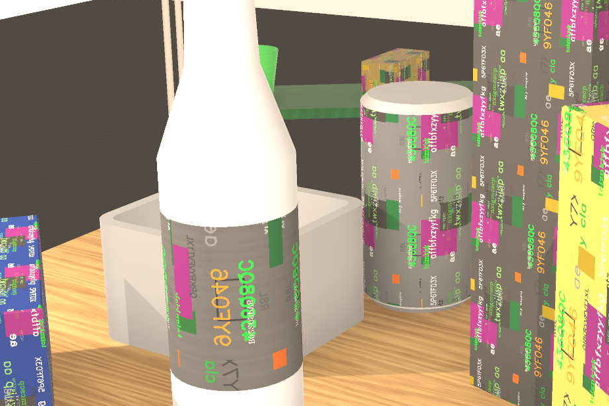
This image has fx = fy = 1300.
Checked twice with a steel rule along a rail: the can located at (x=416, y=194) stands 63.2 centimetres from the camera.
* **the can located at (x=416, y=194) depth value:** 63.2 centimetres
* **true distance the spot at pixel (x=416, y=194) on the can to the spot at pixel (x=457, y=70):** 354.4 centimetres
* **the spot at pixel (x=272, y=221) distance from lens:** 48.3 centimetres
